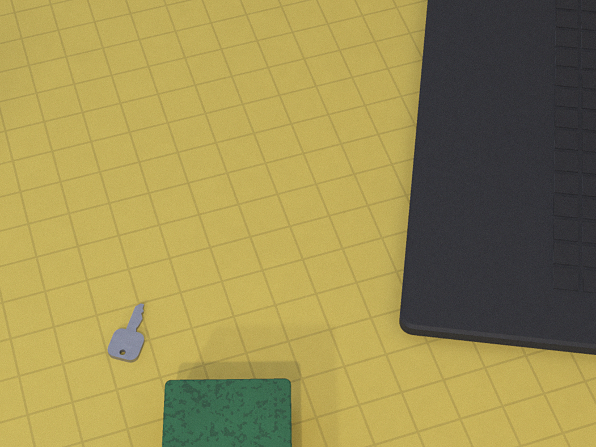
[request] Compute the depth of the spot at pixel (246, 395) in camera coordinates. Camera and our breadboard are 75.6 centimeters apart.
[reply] About 73.9 centimeters
